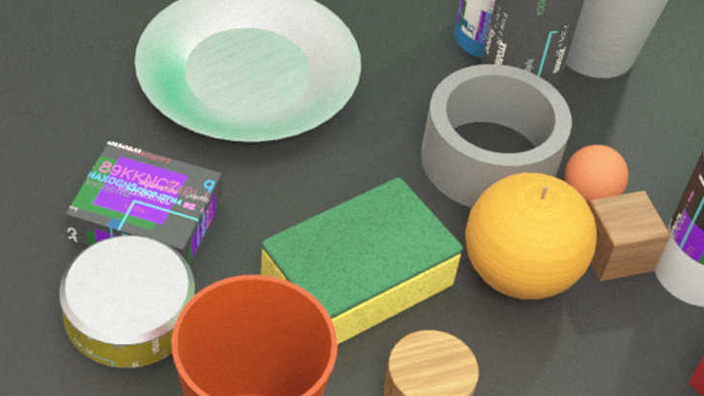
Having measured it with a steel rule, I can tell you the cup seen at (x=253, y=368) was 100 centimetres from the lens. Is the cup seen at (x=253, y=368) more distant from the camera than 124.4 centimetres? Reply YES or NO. NO
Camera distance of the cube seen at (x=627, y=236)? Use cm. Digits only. 110.6
